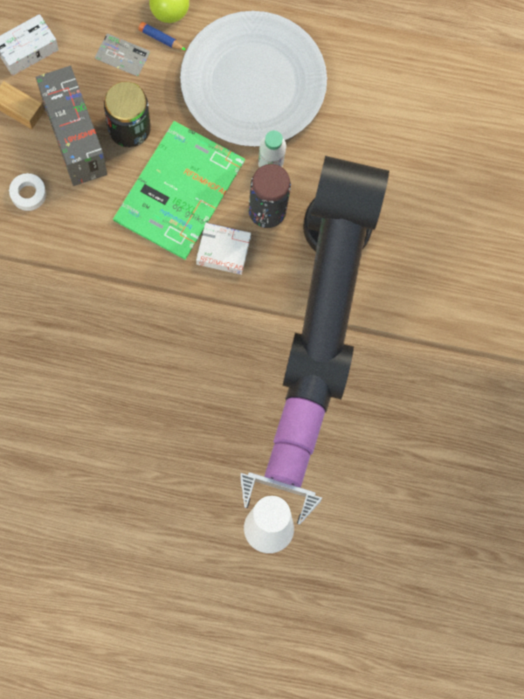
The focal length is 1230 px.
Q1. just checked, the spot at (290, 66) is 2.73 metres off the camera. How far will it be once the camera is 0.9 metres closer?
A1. 1.83 metres

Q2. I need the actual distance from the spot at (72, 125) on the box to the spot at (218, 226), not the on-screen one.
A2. 0.37 metres

